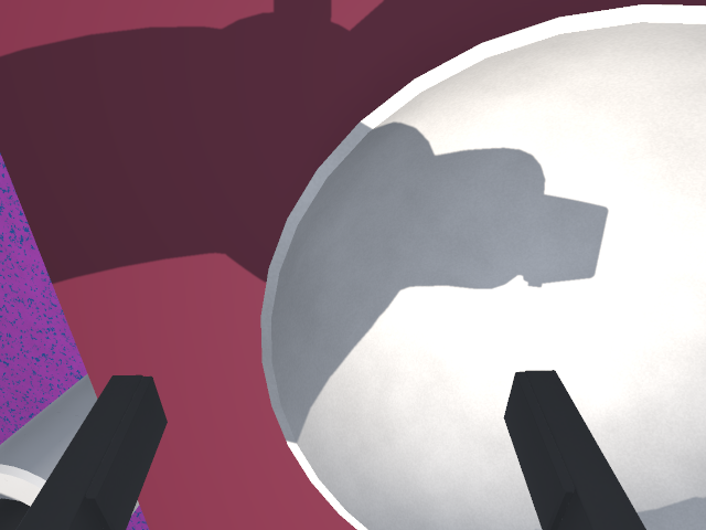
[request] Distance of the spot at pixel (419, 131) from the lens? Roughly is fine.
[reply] The spot at pixel (419, 131) sits about 13 cm away.
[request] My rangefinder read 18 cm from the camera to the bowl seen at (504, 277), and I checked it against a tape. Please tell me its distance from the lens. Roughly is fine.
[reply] No need to estimate: it's 18 cm.
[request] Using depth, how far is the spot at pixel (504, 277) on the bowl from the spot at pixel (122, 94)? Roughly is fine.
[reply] 17 cm
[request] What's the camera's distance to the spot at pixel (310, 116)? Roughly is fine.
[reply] Depth: 18 cm.
